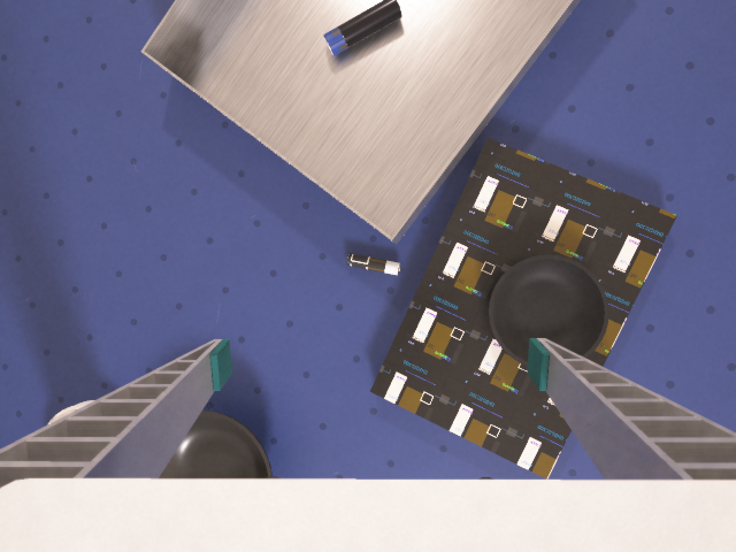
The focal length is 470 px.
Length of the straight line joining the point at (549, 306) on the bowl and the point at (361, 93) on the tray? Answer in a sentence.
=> From the point at (549, 306) on the bowl to the point at (361, 93) on the tray it is 23.3 centimetres.
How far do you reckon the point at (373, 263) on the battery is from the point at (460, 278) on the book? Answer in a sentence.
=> The point at (373, 263) on the battery and the point at (460, 278) on the book are 7.3 centimetres apart.
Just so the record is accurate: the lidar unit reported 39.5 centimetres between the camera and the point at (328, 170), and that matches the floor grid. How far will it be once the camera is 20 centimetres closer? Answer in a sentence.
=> It works out to 19.5 centimetres.
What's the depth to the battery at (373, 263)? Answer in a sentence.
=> The battery at (373, 263) is at a depth of 38.3 centimetres.
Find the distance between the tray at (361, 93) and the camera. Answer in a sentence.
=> Along the camera's viewing axis, the tray at (361, 93) is 39.1 centimetres out.
